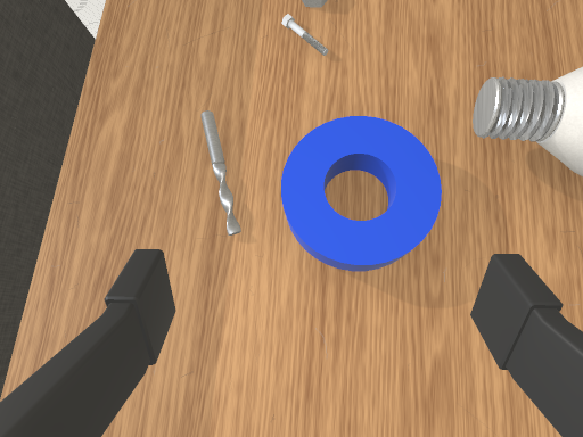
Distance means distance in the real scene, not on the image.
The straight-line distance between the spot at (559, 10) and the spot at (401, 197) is 15.2 centimeters.
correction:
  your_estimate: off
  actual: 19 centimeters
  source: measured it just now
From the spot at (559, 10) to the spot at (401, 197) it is 19 centimeters.
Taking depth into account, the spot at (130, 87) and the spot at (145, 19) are 5.8 centimeters apart.
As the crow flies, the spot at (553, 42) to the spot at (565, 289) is 16.6 centimeters.
